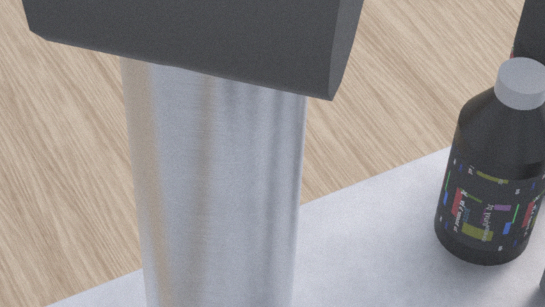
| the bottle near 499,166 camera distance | 31.5 in |
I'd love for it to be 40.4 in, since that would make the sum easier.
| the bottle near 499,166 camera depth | 31.5 in |
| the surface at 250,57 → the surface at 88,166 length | 67.2 in |
